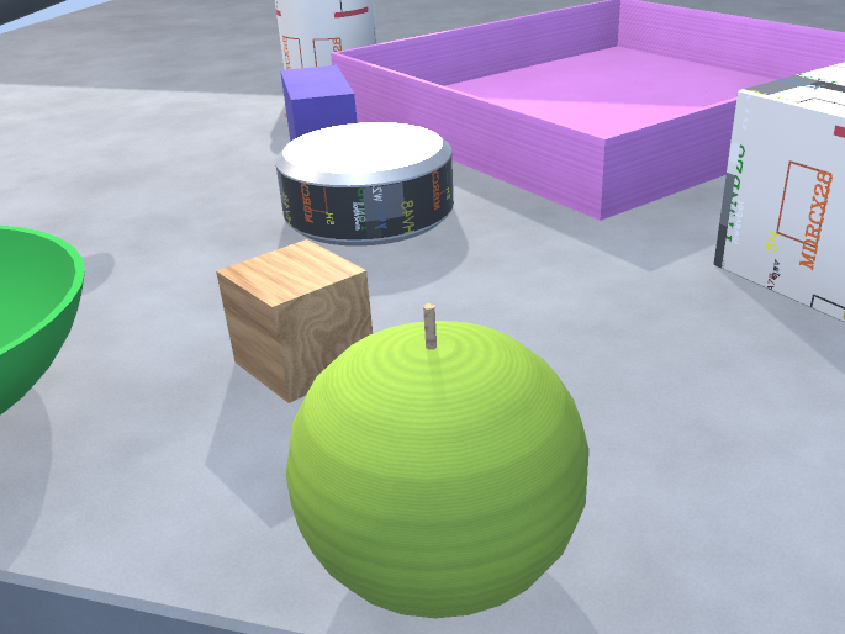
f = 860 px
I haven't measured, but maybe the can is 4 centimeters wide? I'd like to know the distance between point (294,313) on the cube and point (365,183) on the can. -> My estimate is 12.1 centimeters.
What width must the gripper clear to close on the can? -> Close to 8 centimeters.
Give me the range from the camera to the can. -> I'd say 38 centimeters.
